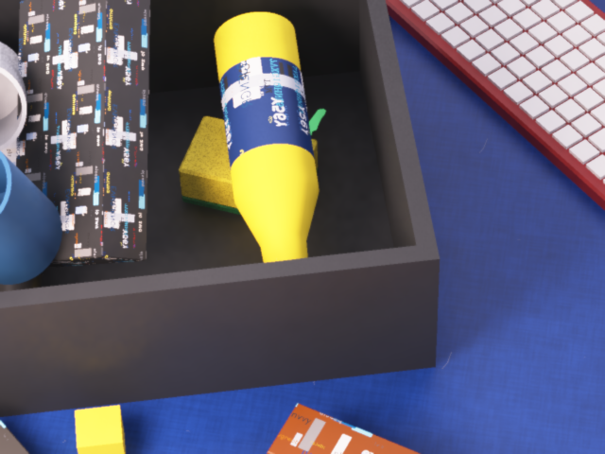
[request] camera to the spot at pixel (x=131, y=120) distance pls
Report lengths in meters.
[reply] 1.35
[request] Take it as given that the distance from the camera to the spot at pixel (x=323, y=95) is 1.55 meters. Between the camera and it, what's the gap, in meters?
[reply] 1.55
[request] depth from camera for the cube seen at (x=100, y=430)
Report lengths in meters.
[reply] 1.32
